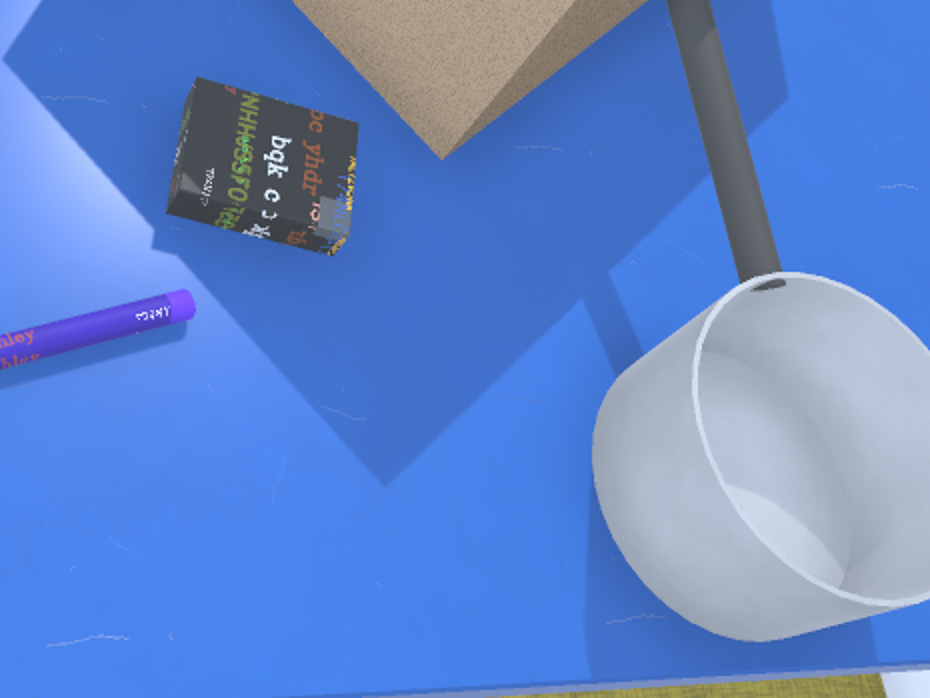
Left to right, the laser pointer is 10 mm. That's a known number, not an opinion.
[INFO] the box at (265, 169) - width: 94 mm.
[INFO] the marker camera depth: 595 mm.
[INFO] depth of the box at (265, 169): 660 mm.
